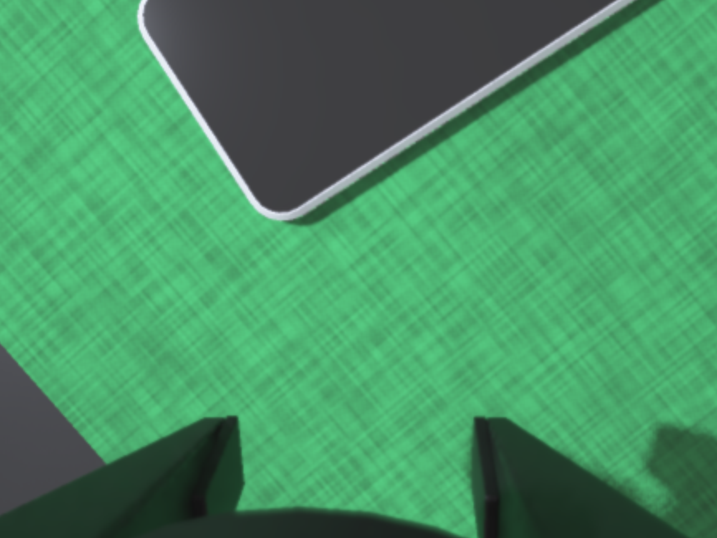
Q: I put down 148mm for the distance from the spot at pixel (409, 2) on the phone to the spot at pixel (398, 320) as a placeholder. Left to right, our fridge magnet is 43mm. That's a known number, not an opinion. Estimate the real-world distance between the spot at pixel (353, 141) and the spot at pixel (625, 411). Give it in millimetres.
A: approx 105mm
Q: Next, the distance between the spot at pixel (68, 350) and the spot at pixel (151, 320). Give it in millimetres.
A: The distance is about 26mm.
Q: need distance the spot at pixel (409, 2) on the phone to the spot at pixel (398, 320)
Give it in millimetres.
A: About 85mm, straight-line.
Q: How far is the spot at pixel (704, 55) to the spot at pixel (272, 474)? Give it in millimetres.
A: Just about 166mm.
